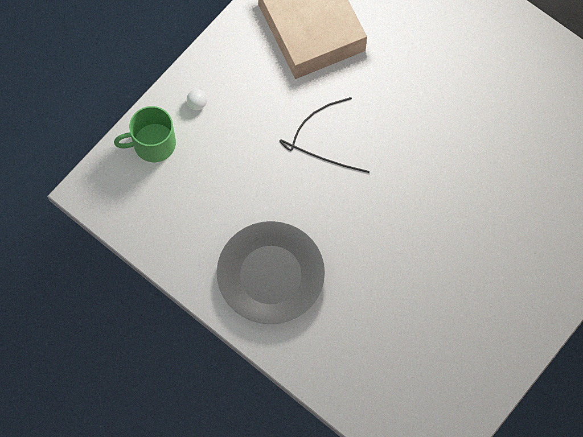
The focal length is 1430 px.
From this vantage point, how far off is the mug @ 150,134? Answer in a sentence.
It's about 9.6 feet away.
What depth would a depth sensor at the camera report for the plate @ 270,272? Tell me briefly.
Roughly 9.3 feet.
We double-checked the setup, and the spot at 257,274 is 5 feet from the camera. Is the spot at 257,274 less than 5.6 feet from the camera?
Yes
